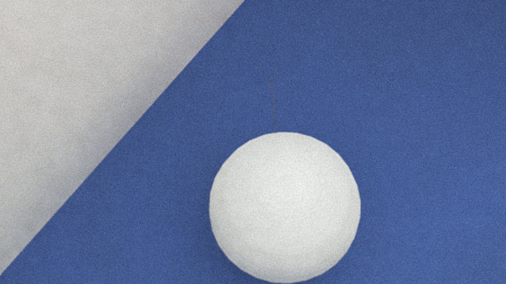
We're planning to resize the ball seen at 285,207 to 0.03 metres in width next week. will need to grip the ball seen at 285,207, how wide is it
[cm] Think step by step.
Depth ≈ 32.8 cm
Edge pixels: (209, 207), (359, 207)
Size in the image = 359 - 209 = 150 px
Focal length ≈ 1270 px
Real size = depth · size in the image / focal length = 32.8 · 150 / 1270 = 3.9 cm
